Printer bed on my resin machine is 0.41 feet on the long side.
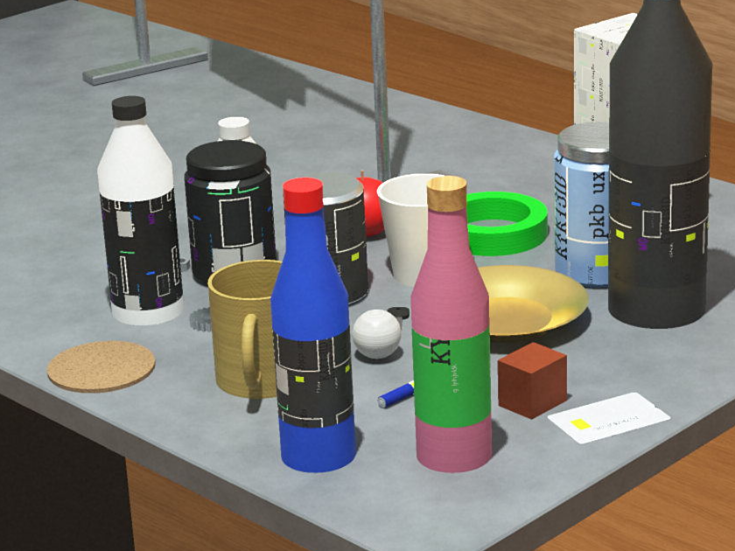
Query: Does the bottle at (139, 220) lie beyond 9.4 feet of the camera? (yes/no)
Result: no
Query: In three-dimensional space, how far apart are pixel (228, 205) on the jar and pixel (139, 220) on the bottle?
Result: approximately 0.3 feet
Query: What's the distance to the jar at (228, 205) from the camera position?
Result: approximately 6.1 feet
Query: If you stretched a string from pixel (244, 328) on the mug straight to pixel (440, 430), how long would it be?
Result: approximately 0.6 feet
